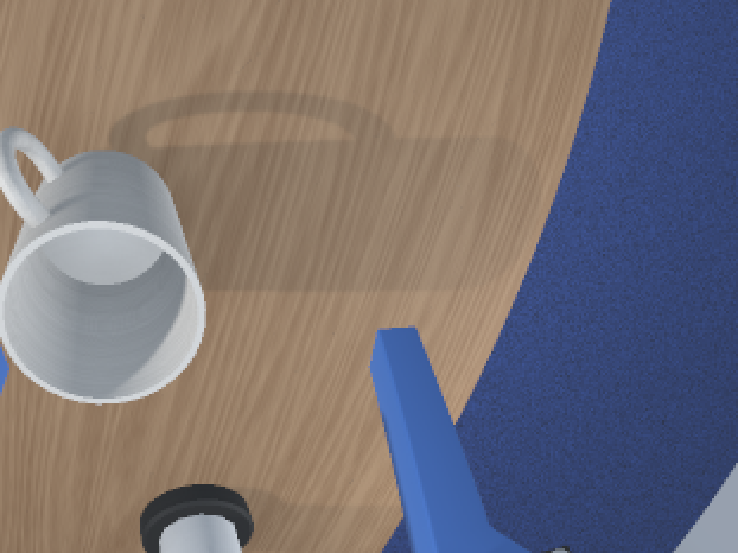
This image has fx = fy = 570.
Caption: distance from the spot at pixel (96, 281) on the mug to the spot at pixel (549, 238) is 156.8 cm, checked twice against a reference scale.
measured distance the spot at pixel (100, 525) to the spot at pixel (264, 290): 24.2 cm.
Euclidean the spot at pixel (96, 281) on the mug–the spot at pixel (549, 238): 156.8 cm.
